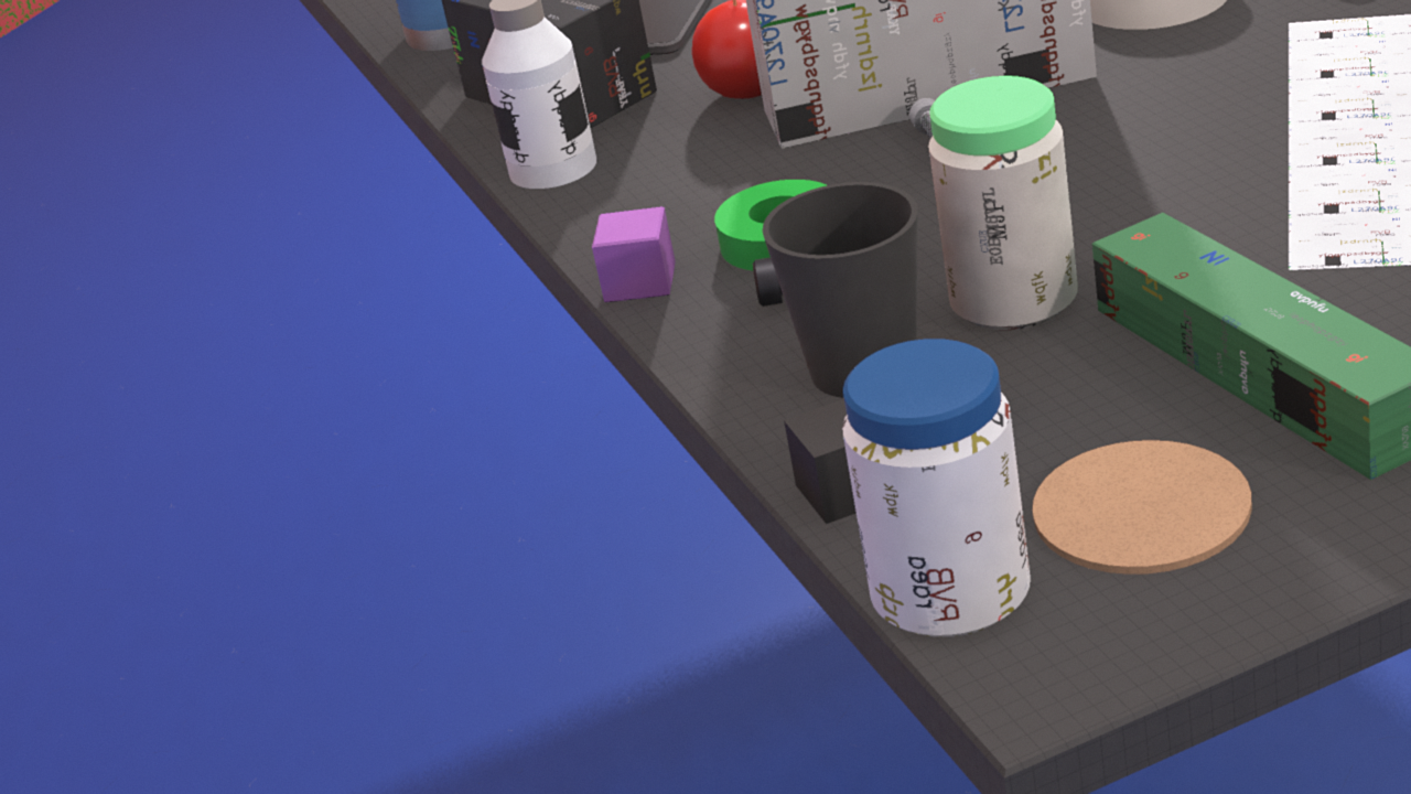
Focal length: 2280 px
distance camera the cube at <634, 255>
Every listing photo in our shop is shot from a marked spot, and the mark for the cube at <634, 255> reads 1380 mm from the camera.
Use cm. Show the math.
Depth = 138.0 cm, as given
So the depth is 138.0 cm.
